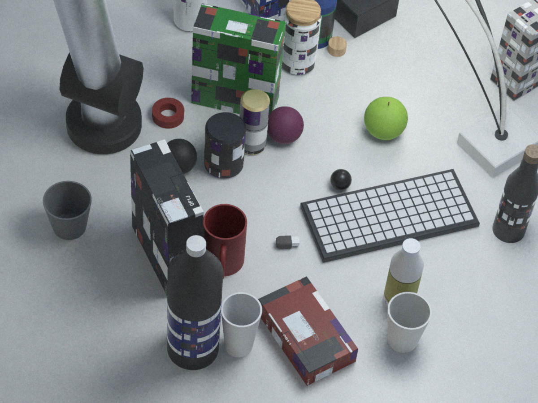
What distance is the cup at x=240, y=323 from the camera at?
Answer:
2.53 m
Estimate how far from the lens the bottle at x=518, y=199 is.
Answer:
2.6 m
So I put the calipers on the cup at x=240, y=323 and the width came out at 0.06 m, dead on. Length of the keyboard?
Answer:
0.31 m
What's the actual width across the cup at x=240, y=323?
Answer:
0.06 m
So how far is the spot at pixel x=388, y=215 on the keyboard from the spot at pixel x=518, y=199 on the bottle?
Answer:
0.25 m
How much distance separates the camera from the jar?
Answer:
2.86 m
